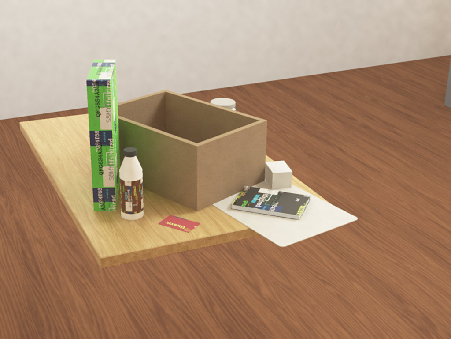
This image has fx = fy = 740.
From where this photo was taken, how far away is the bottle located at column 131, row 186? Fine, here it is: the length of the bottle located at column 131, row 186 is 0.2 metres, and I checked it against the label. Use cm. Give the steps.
Physical size = 20.0 cm (your figure)
Edge pixels: (130, 147), (132, 219)
Size in the image = sqrt((132 - 130)^2 + (219 - 147)^2) = 72 px
Depth = focal length * physical size / size in the image = 740 * 20.0 / 72 = 205.6 cm
